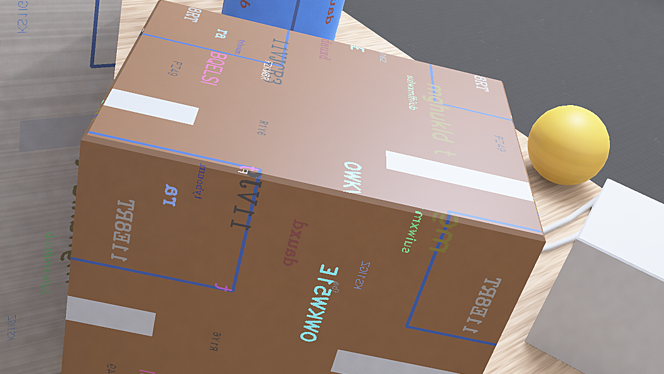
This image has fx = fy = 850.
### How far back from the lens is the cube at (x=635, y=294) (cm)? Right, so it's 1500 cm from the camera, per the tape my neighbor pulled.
About 30.2 cm, going by the photo. Is 1500 cm a typo?

